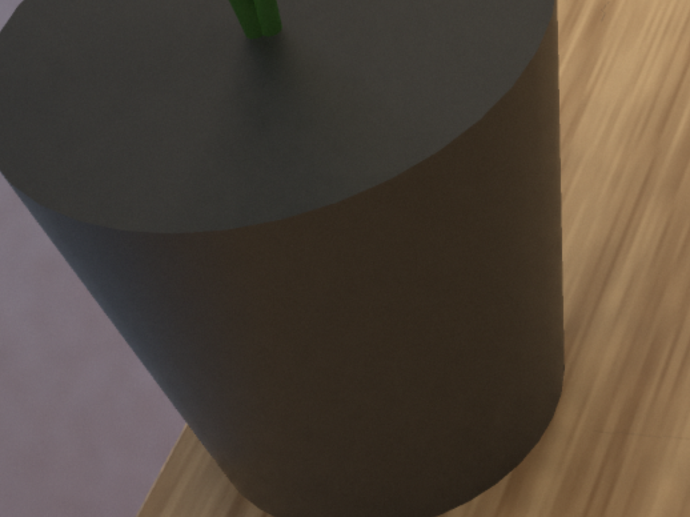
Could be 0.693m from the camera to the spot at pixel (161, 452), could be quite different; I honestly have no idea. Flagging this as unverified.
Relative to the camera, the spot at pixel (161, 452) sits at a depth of 0.964m.
